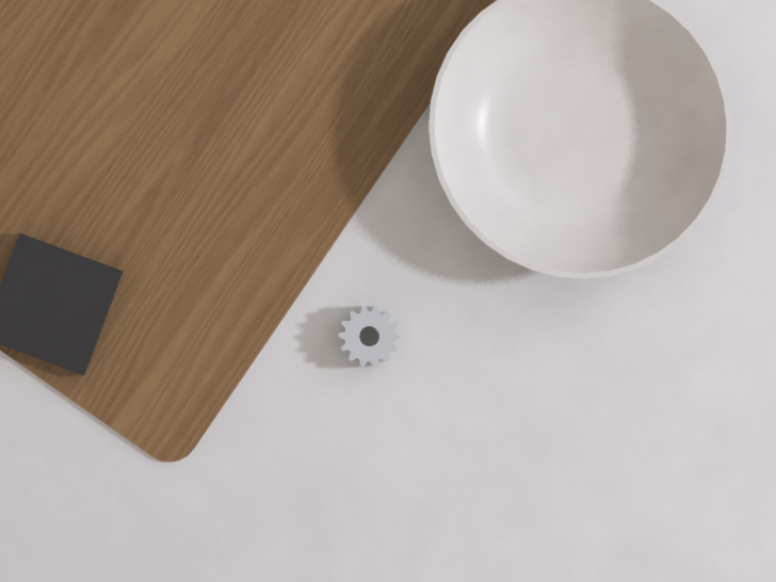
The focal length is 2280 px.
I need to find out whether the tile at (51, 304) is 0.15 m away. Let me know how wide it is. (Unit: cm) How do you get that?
Distance: about 124.7 cm
Endpoints: (0, 285), (103, 323)
Span in pixels = sqrt((103 - 0)^2 + (323 - 285)^2) = 110 px
Real span = distance * span in pixels / focal length = 124.7 * 110 / 2280 = 6.0 cm
